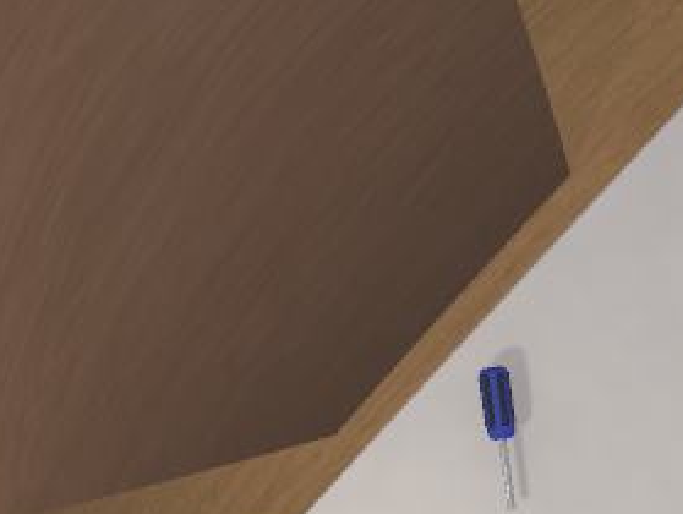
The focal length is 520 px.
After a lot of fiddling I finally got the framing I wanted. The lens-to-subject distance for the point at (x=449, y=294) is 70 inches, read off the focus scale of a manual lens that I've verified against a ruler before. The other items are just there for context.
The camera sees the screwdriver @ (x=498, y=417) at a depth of 19 inches.
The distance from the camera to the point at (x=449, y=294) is 70 inches.
